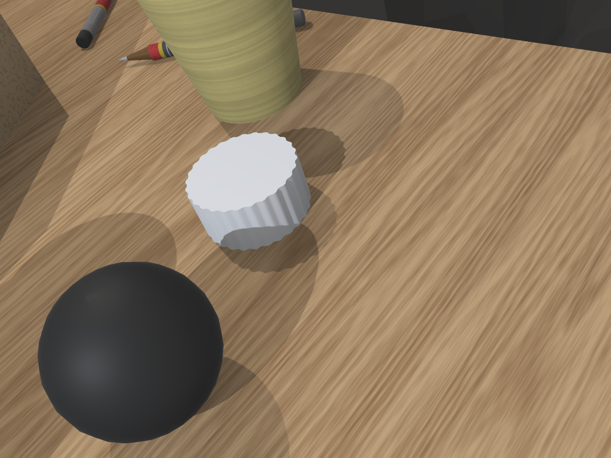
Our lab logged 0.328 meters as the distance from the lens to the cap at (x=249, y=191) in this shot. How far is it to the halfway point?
0.164 meters
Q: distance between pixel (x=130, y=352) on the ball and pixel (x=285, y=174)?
~0.139 meters
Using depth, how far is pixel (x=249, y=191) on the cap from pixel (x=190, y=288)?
~0.087 meters
